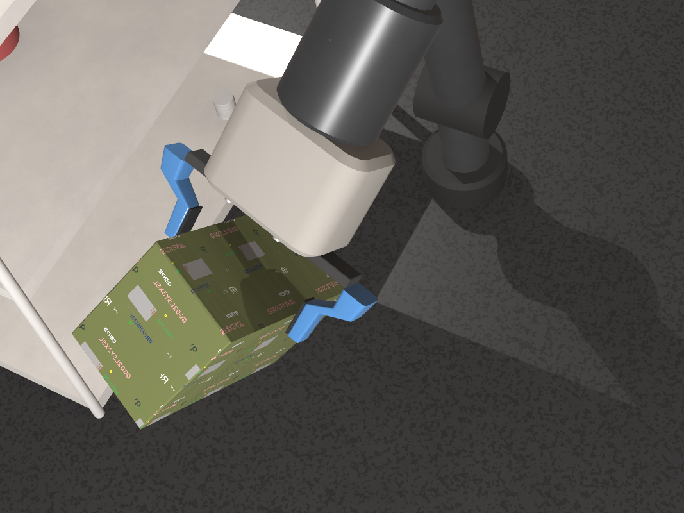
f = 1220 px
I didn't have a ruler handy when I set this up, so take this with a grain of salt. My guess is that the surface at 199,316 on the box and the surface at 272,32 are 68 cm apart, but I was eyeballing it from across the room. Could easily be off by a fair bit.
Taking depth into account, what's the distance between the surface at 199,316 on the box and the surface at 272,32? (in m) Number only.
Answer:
0.584
